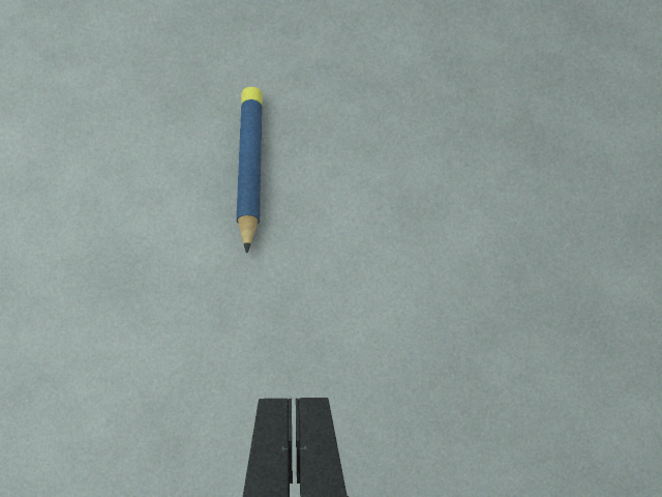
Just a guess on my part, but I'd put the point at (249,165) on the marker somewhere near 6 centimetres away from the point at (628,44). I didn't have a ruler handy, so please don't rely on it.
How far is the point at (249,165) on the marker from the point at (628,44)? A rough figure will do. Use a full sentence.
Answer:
In the real scene, the point at (249,165) on the marker and the point at (628,44) are separated by 34 centimetres, point to point.
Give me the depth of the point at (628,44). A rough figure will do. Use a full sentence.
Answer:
Along the camera's viewing axis, the point at (628,44) is 46 centimetres out.
